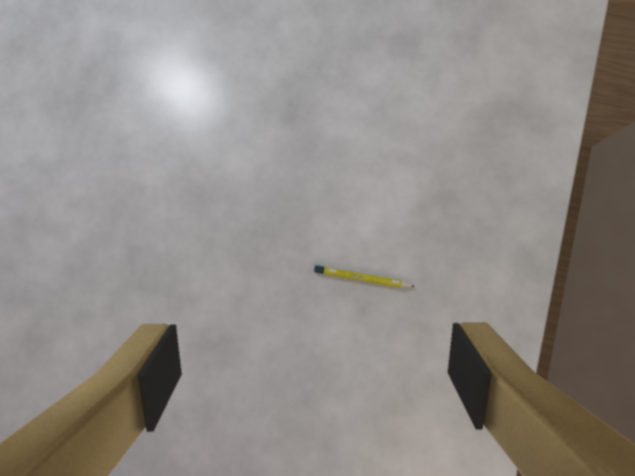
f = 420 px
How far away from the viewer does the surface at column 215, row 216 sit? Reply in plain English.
Measured from the camera, the surface at column 215, row 216 is 416 millimetres away.
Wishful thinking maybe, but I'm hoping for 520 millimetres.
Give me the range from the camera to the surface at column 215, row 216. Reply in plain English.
The surface at column 215, row 216 has a depth from the camera of 416 millimetres.
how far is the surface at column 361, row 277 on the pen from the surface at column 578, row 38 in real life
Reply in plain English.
From the surface at column 361, row 277 on the pen to the surface at column 578, row 38 it is 325 millimetres.
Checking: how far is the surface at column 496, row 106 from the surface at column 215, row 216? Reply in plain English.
The segment joining the surface at column 496, row 106 and the surface at column 215, row 216 has a length of 300 millimetres.
